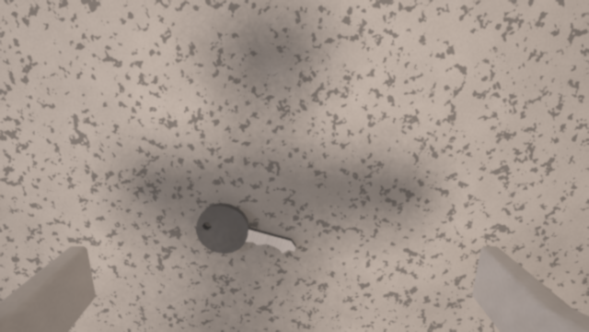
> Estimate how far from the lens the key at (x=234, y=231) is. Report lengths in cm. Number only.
17
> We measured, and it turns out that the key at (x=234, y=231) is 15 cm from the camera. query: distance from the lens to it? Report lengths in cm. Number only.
15
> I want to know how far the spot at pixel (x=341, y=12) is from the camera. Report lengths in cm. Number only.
13
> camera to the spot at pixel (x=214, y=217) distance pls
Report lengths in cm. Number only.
15
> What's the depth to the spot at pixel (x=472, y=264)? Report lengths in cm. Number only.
16
